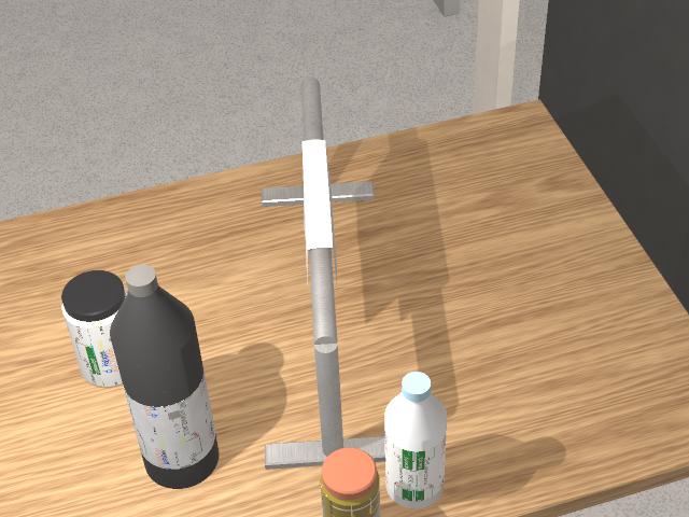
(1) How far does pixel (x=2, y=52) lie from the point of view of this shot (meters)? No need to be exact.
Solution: It's about 3.5 m away.
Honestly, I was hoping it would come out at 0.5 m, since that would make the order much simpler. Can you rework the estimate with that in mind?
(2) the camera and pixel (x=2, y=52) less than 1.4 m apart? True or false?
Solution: false
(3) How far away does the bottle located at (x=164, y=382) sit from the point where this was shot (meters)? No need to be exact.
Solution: About 1.2 m.
